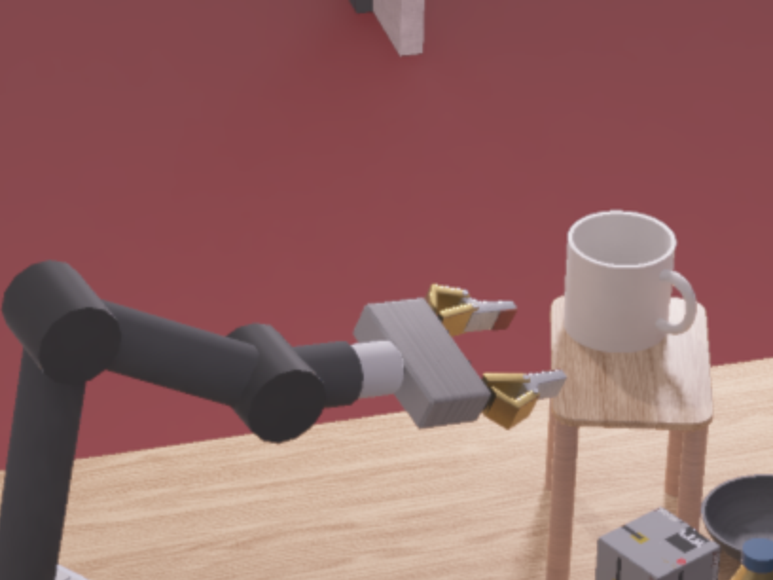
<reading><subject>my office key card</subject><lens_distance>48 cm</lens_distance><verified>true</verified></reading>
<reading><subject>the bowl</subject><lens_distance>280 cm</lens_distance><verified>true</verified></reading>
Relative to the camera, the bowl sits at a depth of 280 cm.
